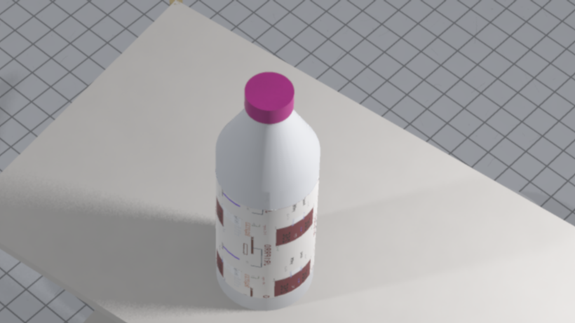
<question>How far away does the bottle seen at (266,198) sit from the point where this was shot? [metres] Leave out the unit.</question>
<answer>1.3</answer>
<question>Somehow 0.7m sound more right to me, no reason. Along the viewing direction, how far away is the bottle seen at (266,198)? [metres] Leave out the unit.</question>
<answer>1.3</answer>
